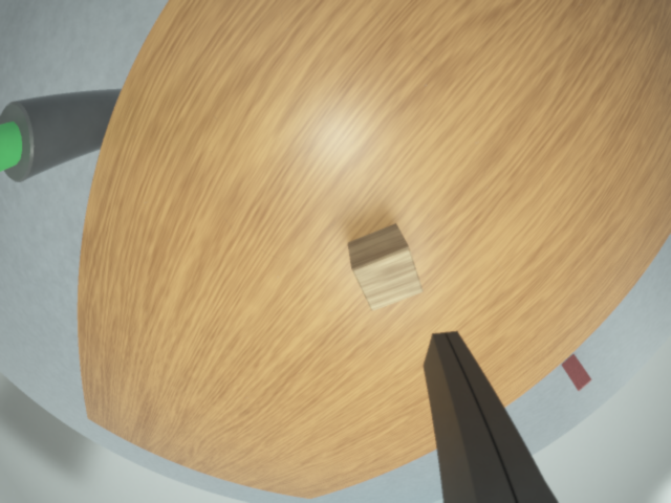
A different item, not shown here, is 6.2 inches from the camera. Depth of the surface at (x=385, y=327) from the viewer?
11.5 inches from the camera.
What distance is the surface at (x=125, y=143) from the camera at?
Its depth is about 7.4 inches.
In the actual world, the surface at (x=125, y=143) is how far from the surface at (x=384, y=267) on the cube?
About 9.3 inches.
